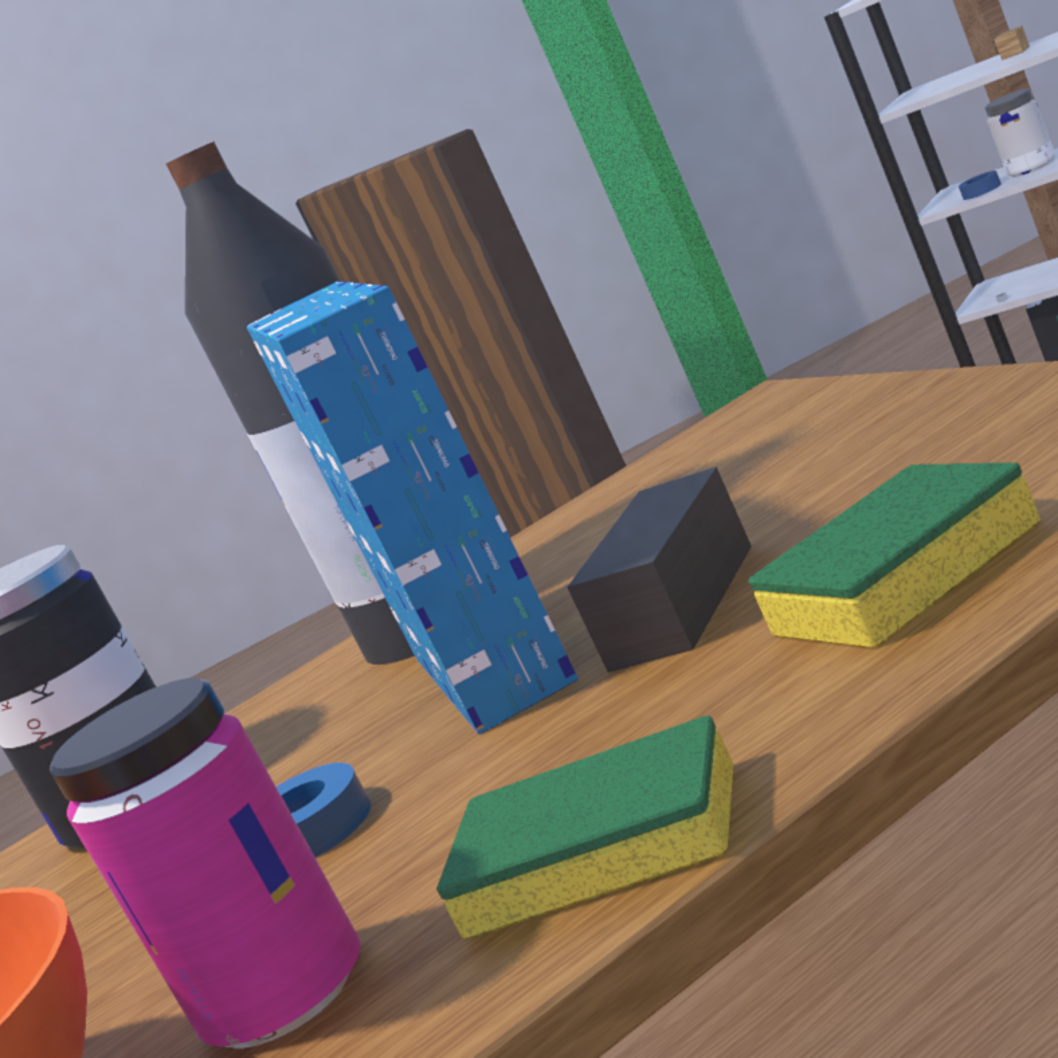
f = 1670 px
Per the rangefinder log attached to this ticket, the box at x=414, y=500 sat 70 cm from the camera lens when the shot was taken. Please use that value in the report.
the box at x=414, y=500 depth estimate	70 cm
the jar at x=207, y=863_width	6 cm
